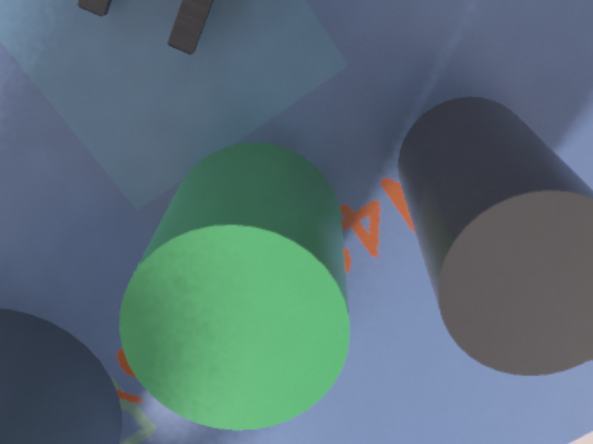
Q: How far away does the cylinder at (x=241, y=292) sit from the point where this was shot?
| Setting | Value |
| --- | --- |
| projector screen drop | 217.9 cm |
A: Around 15.7 cm
